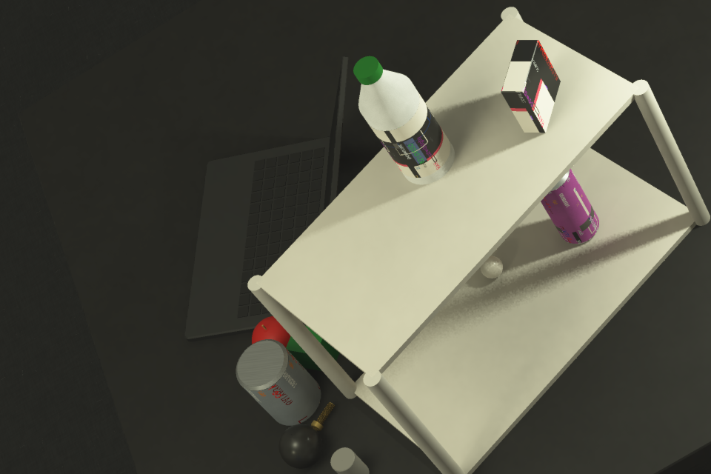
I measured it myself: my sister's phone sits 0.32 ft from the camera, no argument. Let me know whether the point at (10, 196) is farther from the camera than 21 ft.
No.
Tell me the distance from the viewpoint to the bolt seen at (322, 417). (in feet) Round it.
8 ft.
